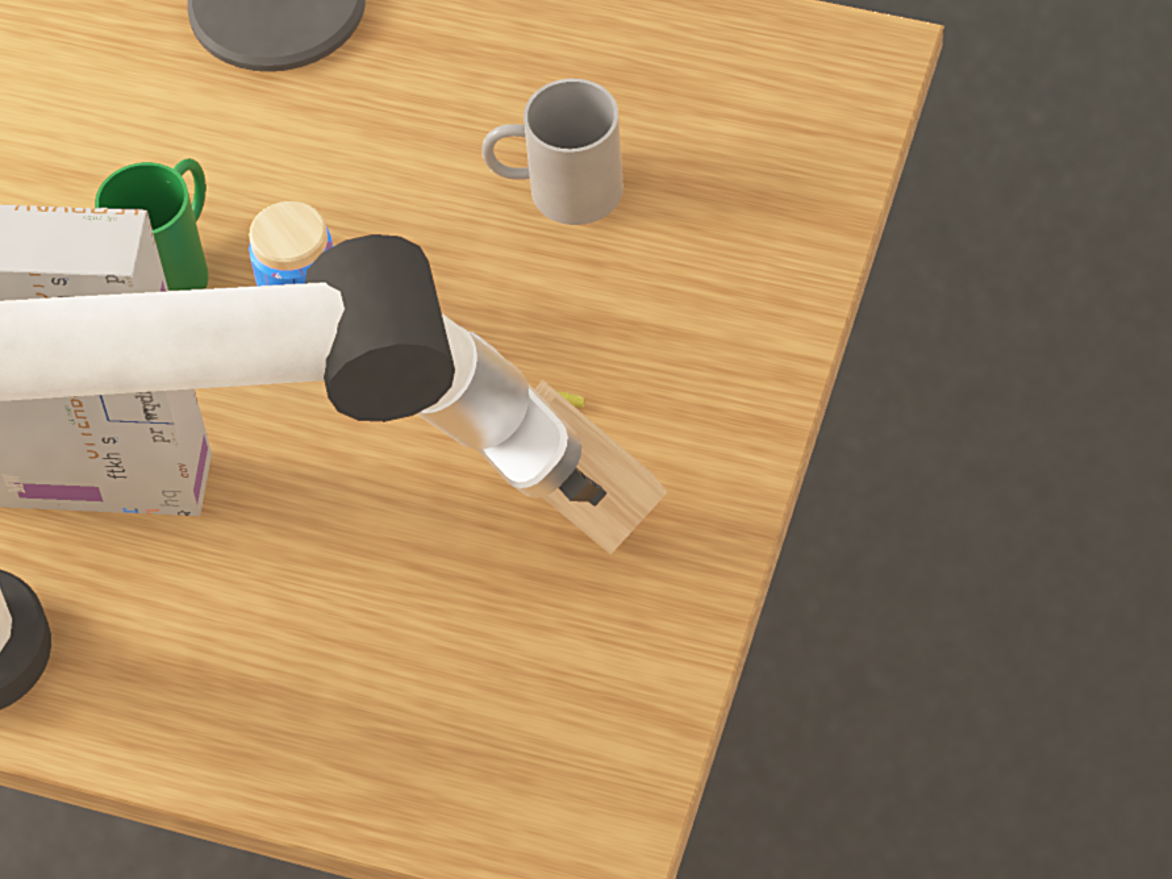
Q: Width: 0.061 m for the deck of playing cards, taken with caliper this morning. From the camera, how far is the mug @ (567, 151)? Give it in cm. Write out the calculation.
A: Physical span ≈ 10.9 cm
Opposite edges: (524, 106), (618, 200)
Span in pixels = √((618 − 524)² + (200 − 106)²) = 133 px
Focal length ≈ 3140 px
Distance from the camera = focal length × physical span / span in pixels = 3140 × 10.9 / 133 = 257.3 cm
